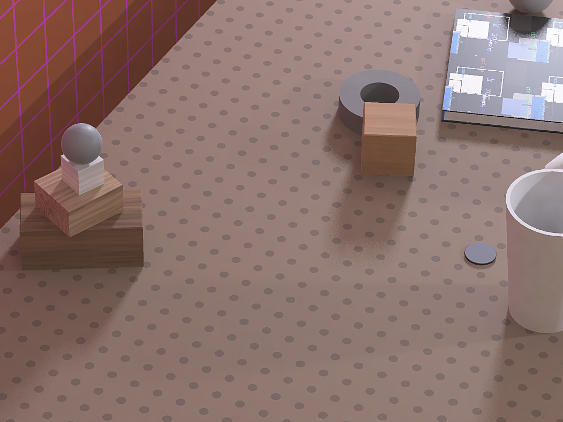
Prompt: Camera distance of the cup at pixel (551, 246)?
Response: ~1.71 metres

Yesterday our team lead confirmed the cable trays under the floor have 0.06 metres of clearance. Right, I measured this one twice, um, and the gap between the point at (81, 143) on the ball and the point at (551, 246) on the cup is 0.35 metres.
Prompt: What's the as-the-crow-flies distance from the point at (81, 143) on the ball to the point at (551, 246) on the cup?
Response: 0.35 metres

